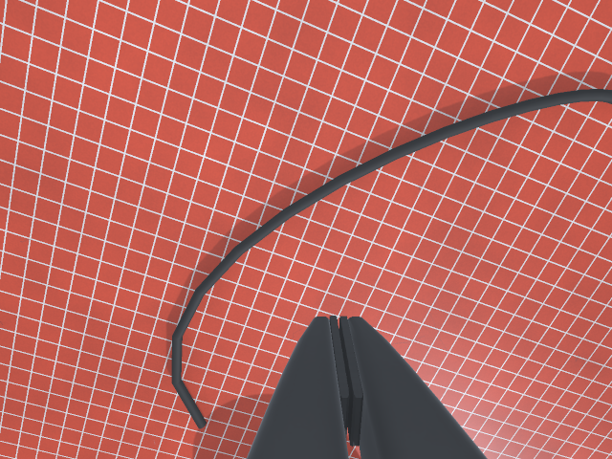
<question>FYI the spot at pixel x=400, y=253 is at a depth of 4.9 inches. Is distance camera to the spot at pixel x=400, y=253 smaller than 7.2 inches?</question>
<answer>Yes.</answer>
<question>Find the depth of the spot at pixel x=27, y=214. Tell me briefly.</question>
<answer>4.6 inches.</answer>
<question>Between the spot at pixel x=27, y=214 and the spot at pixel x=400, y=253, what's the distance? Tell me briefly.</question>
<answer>Straight line: 5 inches.</answer>
